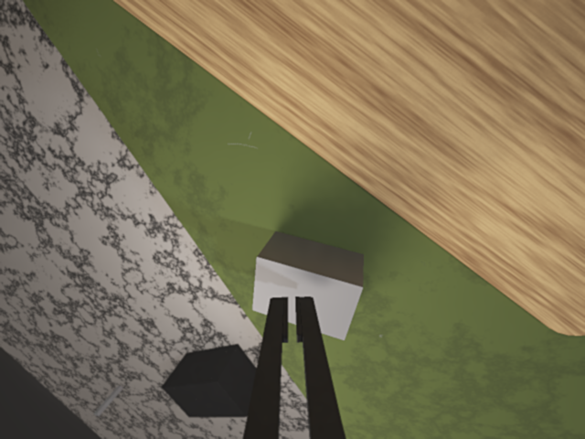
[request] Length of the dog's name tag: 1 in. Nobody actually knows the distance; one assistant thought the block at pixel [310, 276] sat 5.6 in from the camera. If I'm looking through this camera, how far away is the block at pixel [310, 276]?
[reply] About 5 in
